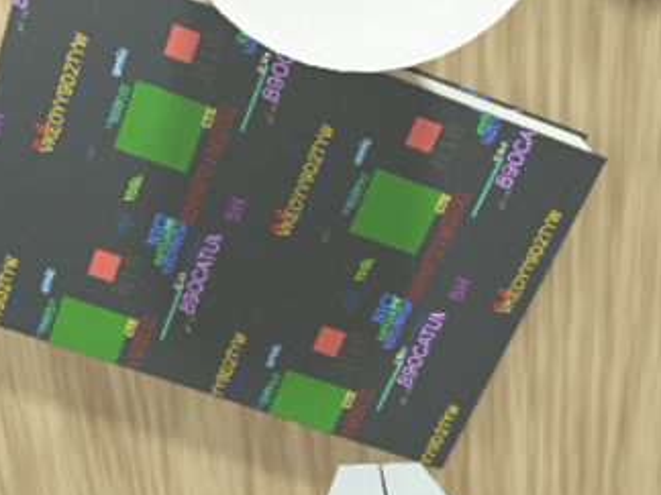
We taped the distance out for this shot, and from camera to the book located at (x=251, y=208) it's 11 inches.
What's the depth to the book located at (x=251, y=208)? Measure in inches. 11
